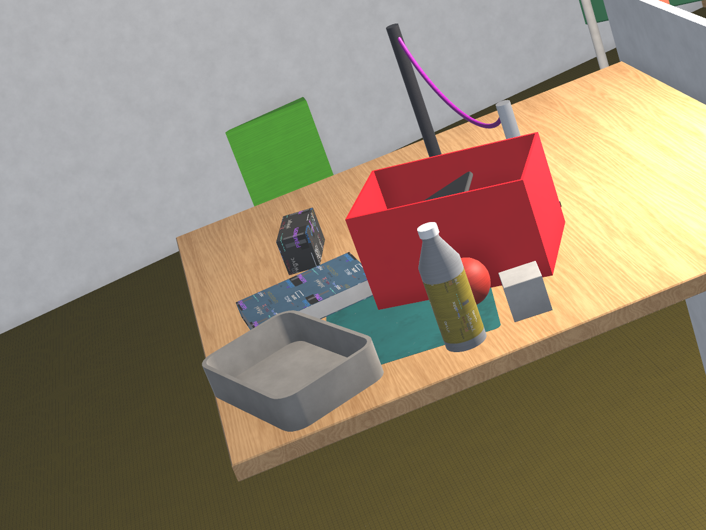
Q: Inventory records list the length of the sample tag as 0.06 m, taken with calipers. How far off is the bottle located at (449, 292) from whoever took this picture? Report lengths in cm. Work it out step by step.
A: True size ≈ 20.3 cm
Opposite edges: (425, 223), (468, 349)
Apparent size = √((468 − 425)² + (349 − 223)²) = 133 px
Focal length ≈ 1410 px
Distance from the camera = focal length × true size / apparent size = 1410 × 20.3 / 133 = 215.2 cm
